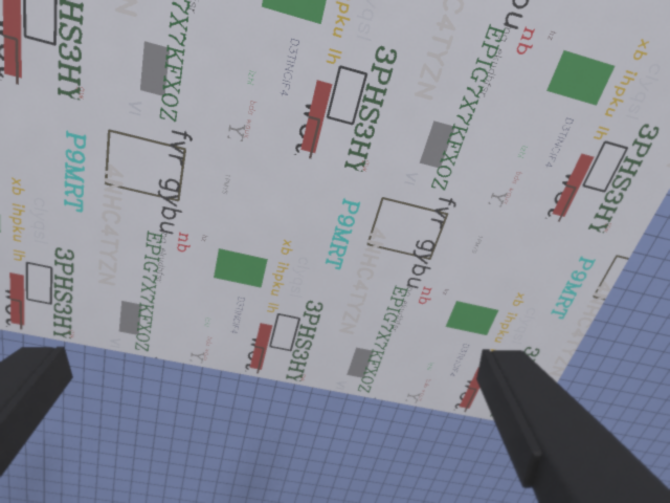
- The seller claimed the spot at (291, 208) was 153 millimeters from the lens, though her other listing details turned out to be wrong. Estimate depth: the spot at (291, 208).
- Approx. 183 millimeters
